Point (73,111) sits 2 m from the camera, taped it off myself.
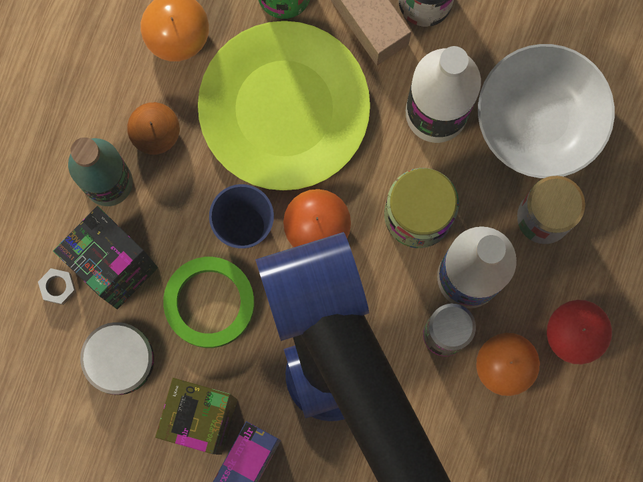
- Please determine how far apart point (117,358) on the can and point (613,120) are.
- 0.57 m
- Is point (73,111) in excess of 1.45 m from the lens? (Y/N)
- Y
